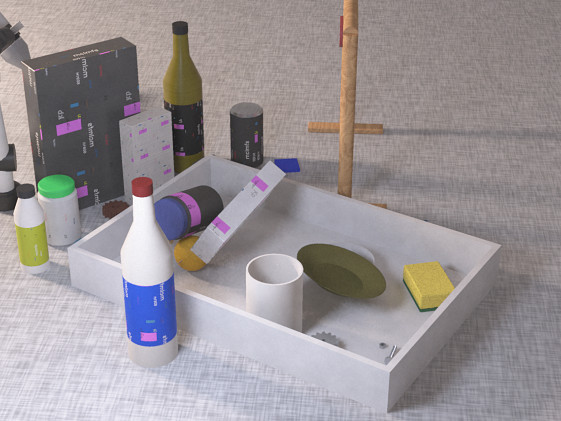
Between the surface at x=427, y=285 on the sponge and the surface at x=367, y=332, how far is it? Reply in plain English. It comes to 0.14 m.
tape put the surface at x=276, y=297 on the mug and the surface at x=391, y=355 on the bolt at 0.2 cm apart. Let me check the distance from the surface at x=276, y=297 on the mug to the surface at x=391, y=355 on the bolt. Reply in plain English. It looks closer to 0.2 m, so I'd double-check that 0.2 cm.
